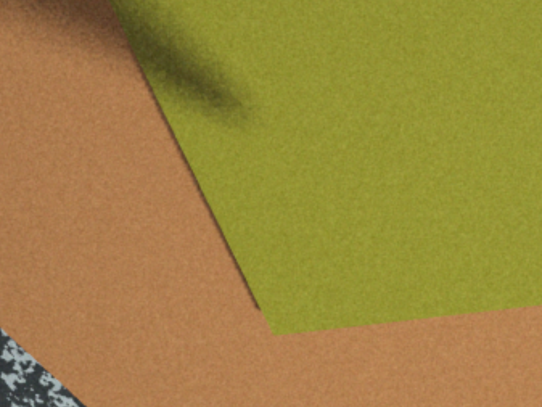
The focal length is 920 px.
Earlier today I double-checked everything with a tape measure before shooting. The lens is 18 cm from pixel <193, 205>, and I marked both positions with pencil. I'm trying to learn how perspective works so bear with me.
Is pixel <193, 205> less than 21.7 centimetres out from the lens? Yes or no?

yes

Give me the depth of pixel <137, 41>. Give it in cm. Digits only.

15.9

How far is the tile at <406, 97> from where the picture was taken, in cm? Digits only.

14.4

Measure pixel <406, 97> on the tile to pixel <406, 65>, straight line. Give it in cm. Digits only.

0.5

